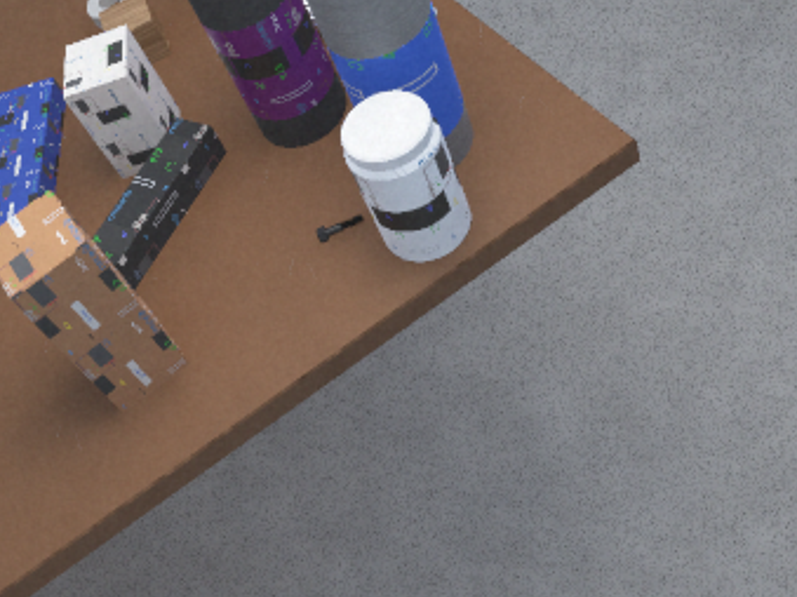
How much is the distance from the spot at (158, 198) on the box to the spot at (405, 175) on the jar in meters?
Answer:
Around 0.277 metres.
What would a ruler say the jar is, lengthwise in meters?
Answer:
Around 0.142 metres.
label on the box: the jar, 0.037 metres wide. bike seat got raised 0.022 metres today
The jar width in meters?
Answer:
0.037 metres.
